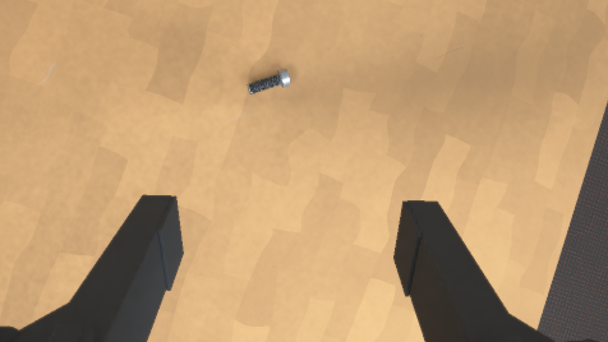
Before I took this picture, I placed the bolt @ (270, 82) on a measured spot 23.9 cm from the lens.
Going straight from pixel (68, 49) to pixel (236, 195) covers 12.5 cm.
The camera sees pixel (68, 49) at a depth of 22 cm.
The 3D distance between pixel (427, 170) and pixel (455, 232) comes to 15.4 cm.
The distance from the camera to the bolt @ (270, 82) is 23.9 cm.
